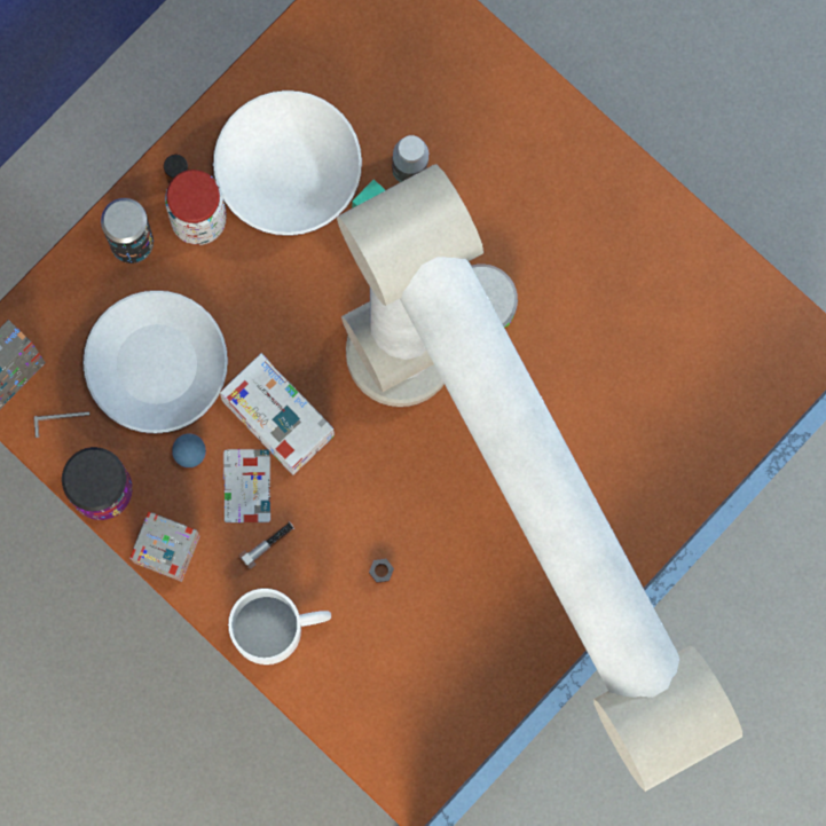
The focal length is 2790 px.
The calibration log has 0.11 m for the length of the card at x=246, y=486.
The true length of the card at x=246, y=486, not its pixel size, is 0.11 m.
